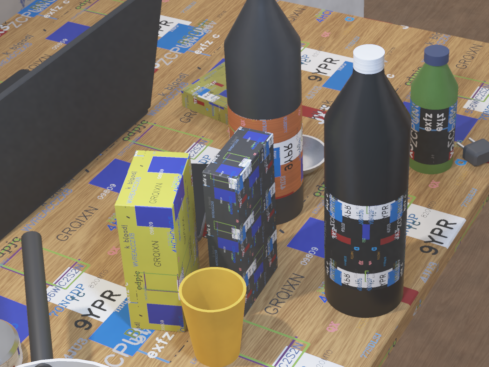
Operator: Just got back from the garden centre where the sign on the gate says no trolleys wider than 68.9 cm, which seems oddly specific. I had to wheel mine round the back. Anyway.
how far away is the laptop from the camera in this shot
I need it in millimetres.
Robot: about 1386mm
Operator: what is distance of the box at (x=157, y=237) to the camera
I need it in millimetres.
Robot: about 1213mm
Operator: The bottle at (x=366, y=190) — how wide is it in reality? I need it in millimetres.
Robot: about 86mm
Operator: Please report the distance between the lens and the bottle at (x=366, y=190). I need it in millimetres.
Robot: about 1180mm
